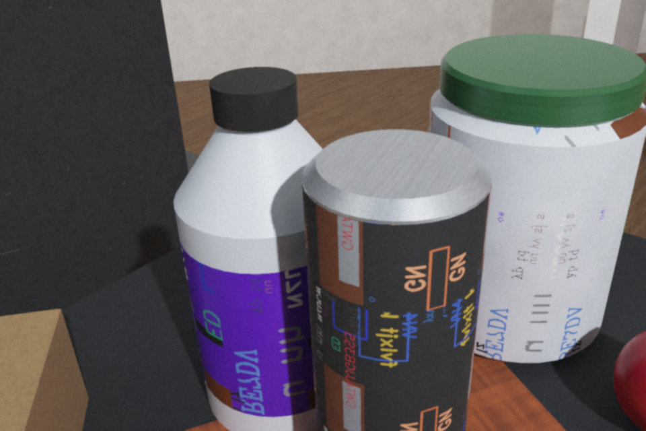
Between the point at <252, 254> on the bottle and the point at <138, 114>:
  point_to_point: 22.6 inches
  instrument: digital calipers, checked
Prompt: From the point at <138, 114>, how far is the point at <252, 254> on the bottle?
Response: According to the information above, 22.6 inches.

